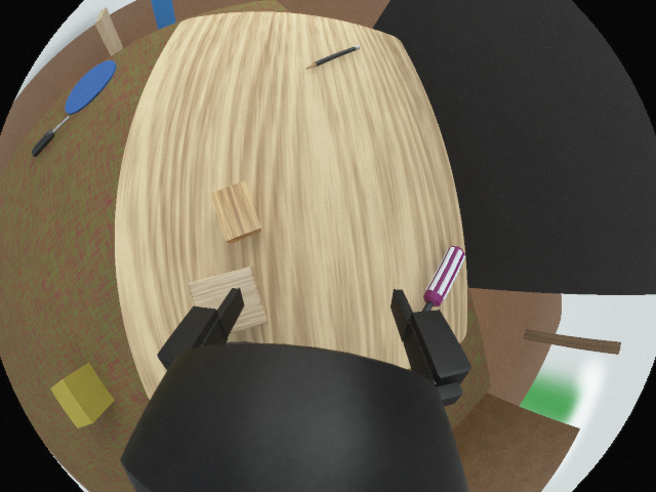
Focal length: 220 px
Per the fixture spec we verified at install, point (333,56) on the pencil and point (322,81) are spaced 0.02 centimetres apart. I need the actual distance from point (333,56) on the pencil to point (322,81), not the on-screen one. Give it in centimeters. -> I think there's been a mix-up: it looks like 5.3 centimetres, not 0.02 centimetres.
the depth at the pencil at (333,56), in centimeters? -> Roughly 20.3 centimetres.
